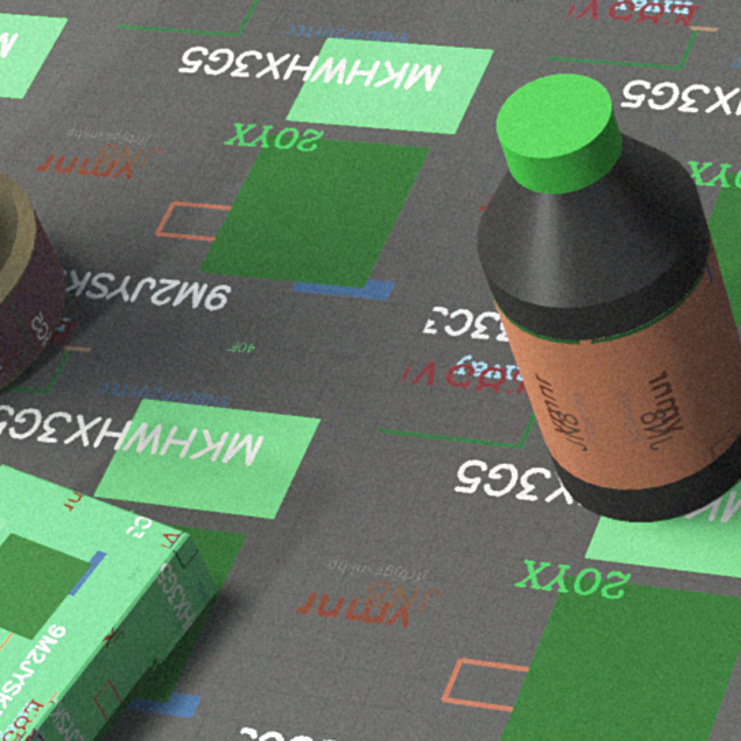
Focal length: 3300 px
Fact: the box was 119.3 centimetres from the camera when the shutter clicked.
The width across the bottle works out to 7.8 centimetres.
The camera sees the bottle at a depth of 113.3 centimetres.
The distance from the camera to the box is 119.3 centimetres.
